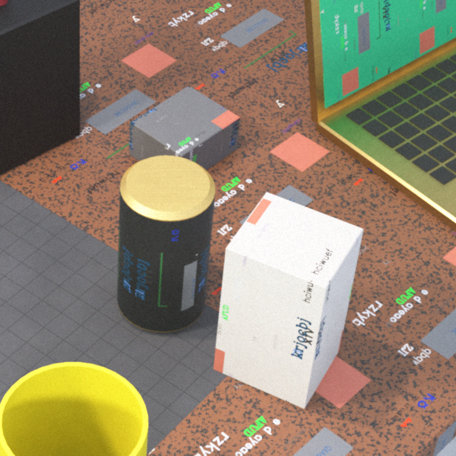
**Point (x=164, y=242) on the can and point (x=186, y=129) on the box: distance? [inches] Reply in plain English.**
A string stretched from point (x=164, y=242) on the can to point (x=186, y=129) on the box would measure 8 in.

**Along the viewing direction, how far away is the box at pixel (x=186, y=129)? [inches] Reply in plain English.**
The depth of the box at pixel (x=186, y=129) is 44.3 in.

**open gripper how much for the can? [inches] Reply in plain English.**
The physical width of the can comes out to 2.5 in.

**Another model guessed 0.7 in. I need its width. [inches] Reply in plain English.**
The width across the can works out to 2.5 in.

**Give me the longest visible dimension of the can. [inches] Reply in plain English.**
The overall length of the can works out to 5.2 in.

